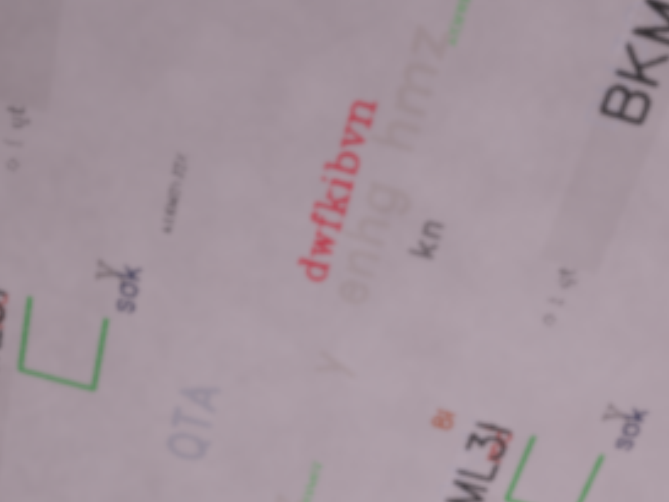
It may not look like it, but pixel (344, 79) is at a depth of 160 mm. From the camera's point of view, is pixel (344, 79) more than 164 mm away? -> No.
